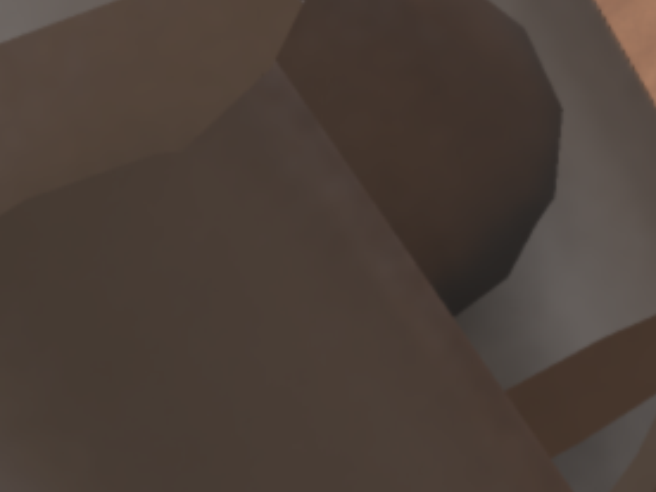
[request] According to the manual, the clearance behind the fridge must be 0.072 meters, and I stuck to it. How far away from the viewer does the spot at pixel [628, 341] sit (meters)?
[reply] 0.57
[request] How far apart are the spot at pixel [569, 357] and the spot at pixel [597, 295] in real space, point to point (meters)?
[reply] 0.007
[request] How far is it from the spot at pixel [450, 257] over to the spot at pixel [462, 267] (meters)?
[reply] 0.007
